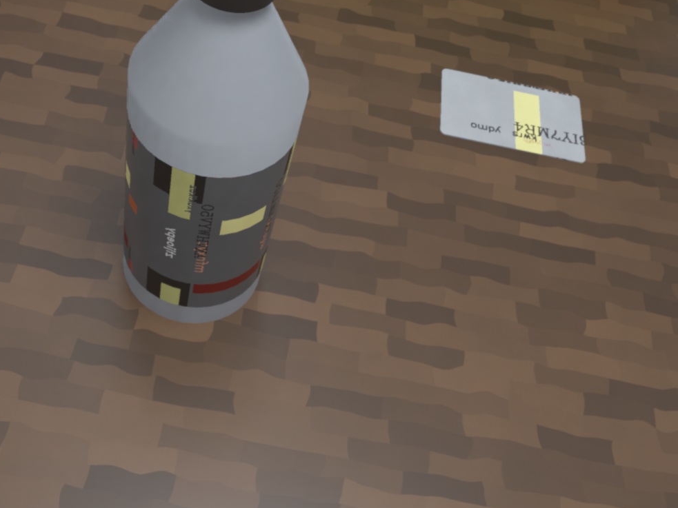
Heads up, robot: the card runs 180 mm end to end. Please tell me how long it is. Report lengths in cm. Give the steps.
Real size ≈ 18.0 cm (given)
Answer: 18.0 cm
